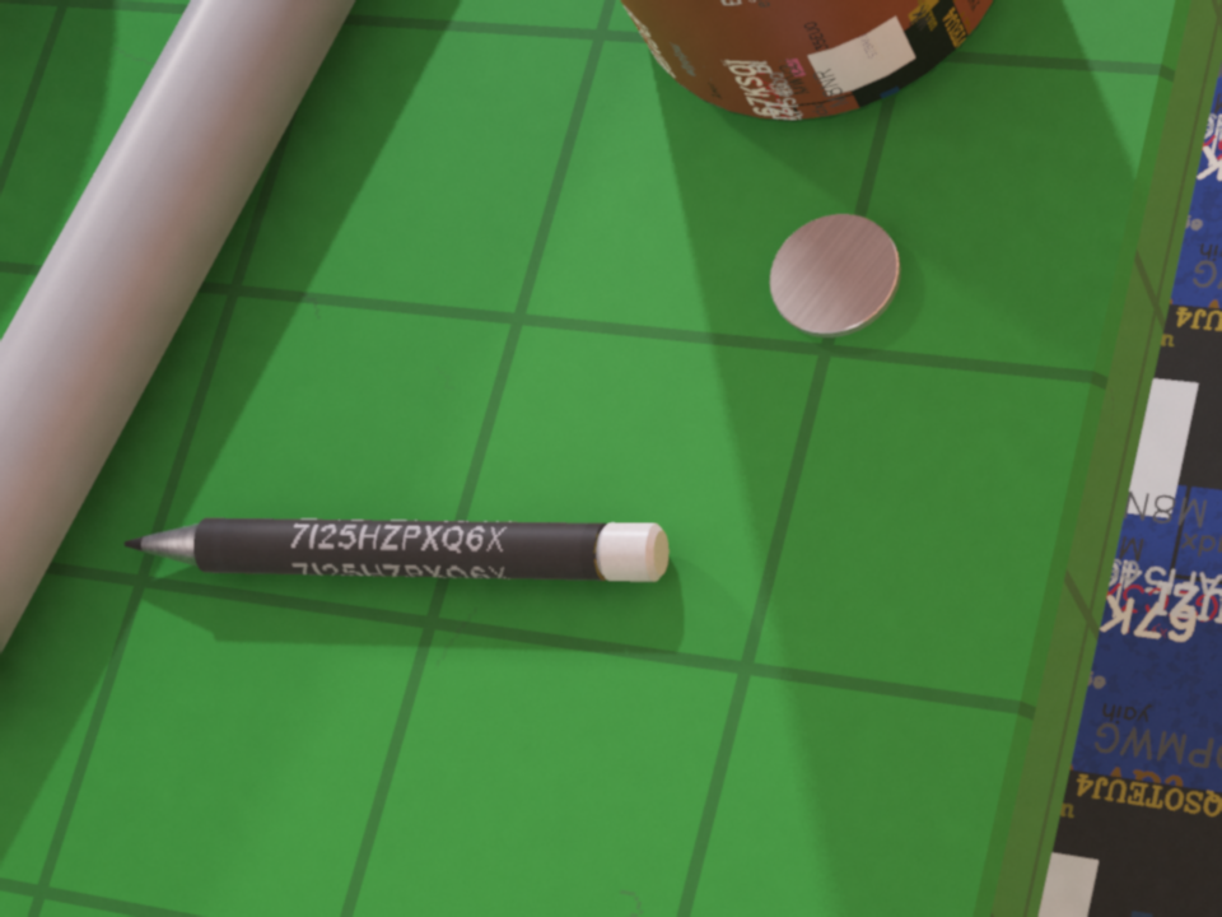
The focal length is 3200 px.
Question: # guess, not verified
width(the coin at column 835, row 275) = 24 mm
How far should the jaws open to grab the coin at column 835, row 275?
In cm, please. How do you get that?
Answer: Distance from the camera ≈ 50.8 cm
Edge pixels: (776, 305), (894, 246)
Span in the image = √((894 - 776)² + (305 - 246)²) = 132 px
Actual span = distance from the camera × span in the image / focal length = 50.8 × 132 / 3200 = 2.1 cm
